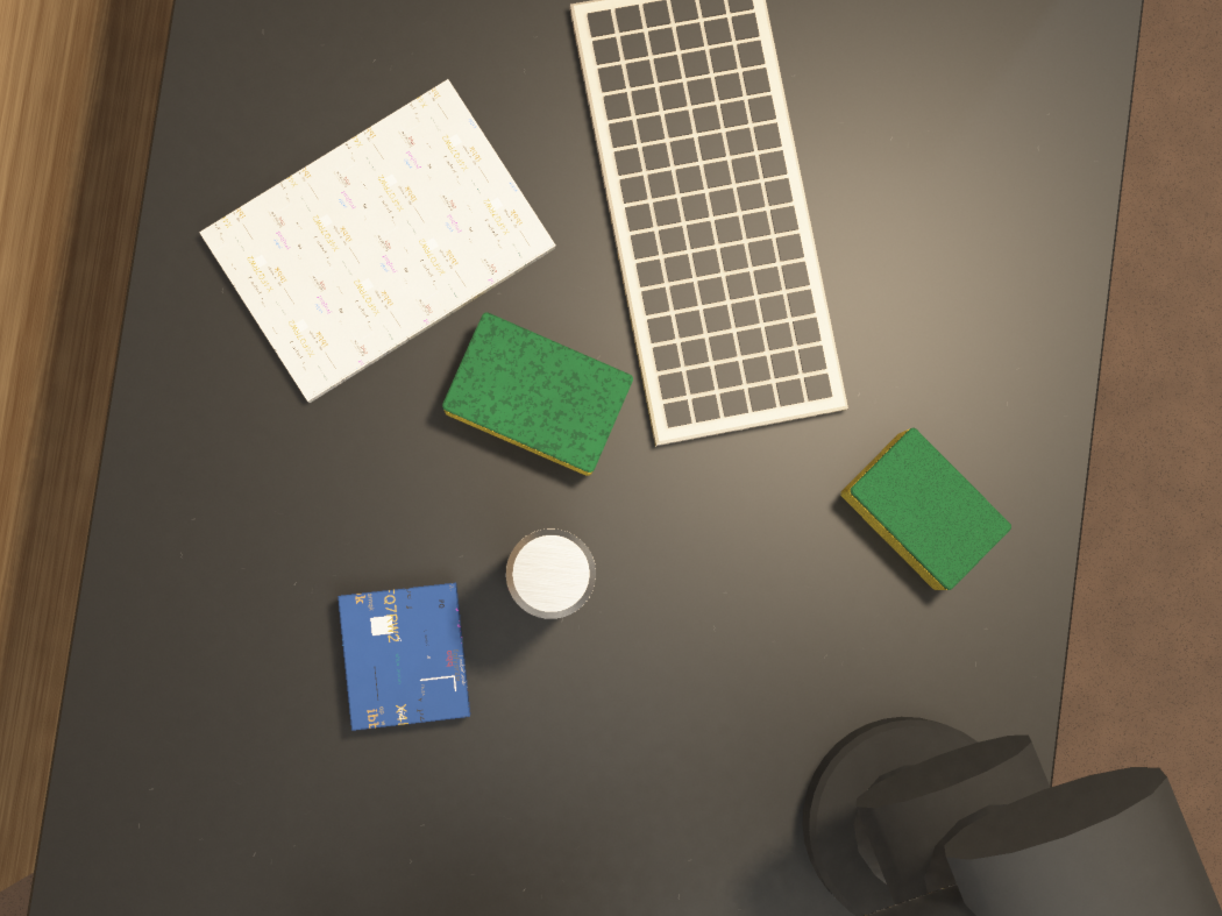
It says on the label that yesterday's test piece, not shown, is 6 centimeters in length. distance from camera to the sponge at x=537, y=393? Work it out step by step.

Actual size ≈ 10.5 cm
Opposite edges: (462, 361), (613, 427)
Size in the image = √((613 - 462)² + (427 - 361)²) = 165 px
Focal length ≈ 1820 px
Distance from the camera = focal length × actual size / size in the image = 1820 × 10.5 / 165 = 115.8 cm
